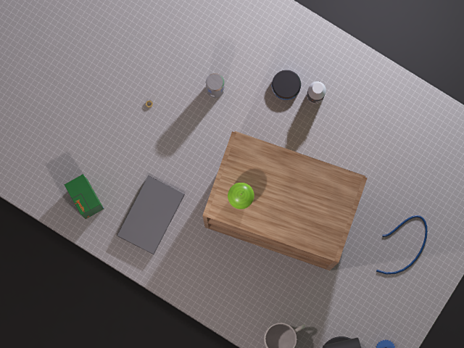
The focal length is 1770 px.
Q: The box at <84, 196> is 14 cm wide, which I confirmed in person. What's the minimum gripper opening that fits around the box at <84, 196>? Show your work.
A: Physical size = 14.0 cm (your figure)
No estimate is needed, so the answer is 14.0 cm.
